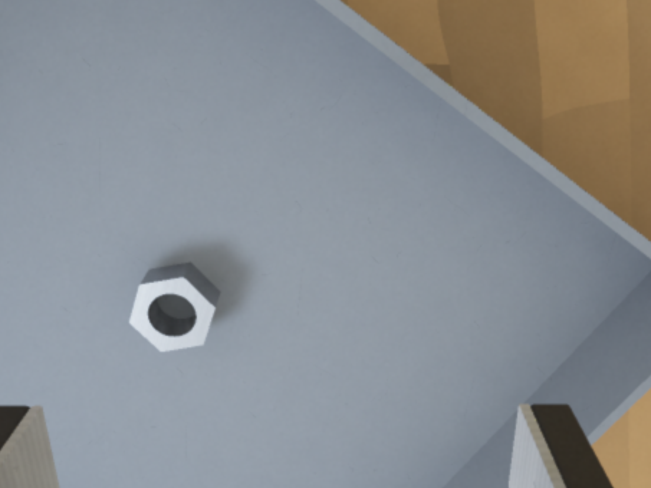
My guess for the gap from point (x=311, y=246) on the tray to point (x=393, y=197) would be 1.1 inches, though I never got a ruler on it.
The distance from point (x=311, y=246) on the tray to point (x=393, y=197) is 1.3 inches.
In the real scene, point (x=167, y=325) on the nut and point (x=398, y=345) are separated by 3.3 inches, point to point.
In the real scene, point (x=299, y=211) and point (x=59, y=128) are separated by 3.2 inches, point to point.
